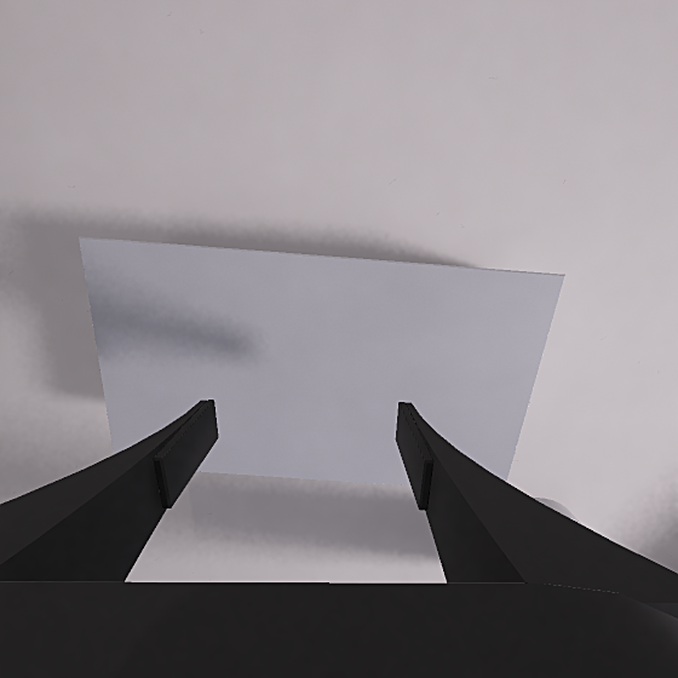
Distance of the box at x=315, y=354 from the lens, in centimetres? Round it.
~14 centimetres.

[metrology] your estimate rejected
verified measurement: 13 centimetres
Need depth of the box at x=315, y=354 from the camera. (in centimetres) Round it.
13 centimetres.

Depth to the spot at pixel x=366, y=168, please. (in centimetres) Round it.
~16 centimetres.

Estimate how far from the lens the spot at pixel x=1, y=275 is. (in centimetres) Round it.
~18 centimetres.

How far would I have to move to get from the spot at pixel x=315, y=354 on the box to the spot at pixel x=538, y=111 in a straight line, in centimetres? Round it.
~18 centimetres.

